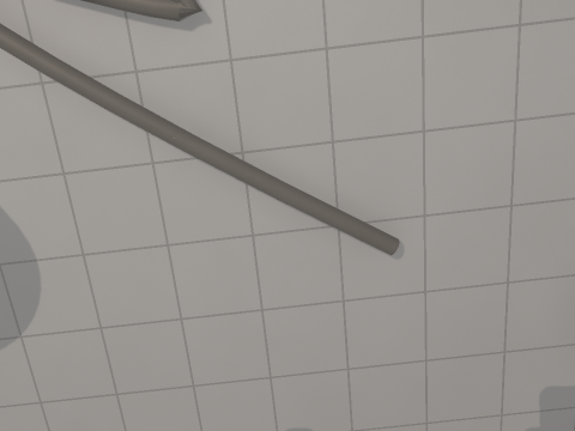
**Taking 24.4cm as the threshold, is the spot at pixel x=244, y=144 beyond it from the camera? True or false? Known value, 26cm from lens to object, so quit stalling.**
True

